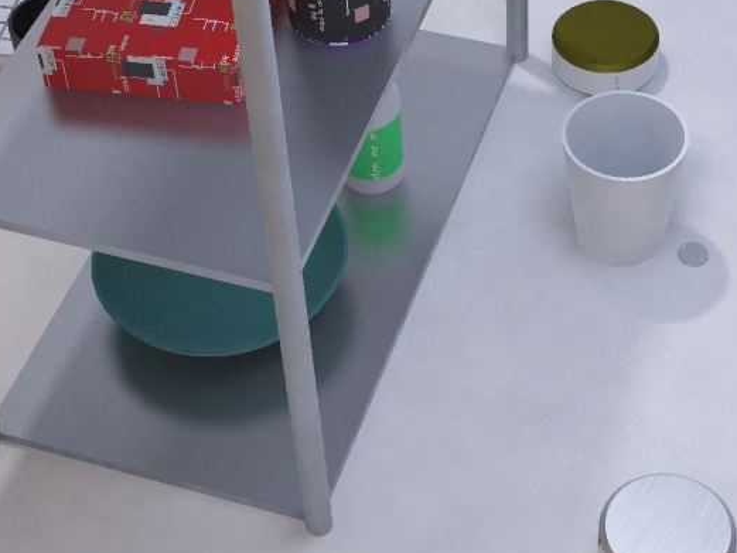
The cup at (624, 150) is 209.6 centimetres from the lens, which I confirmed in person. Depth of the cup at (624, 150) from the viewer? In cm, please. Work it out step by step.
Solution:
Depth ≈ 209.6 cm (your figure)
So the depth is 209.6 cm.
